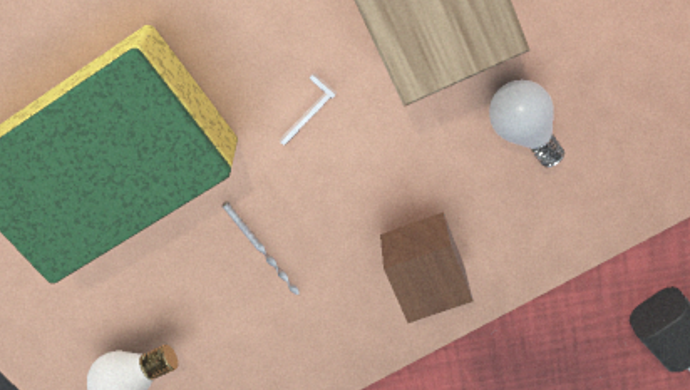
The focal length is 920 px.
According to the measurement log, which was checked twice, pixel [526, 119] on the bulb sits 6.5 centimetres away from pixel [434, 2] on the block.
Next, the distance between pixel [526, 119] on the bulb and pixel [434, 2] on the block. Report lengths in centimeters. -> 6.5
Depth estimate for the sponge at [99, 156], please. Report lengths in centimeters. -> 32.7
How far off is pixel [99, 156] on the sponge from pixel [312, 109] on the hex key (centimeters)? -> 8.2
